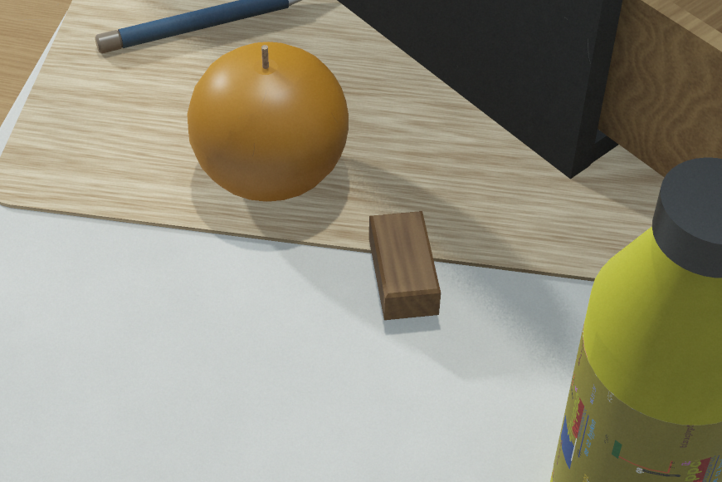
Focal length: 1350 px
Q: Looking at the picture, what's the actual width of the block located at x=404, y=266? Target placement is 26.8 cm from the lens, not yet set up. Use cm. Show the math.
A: Distance from the camera ≈ 50.8 cm
Edge pixels: (375, 270), (432, 260)
Size in pixels = √((432 − 375)² + (270 − 260)²) = 58 px
Physical size = distance from the camera × size in pixels ÷ focal length = 50.8 × 58 ÷ 1350 = 2.2 cm
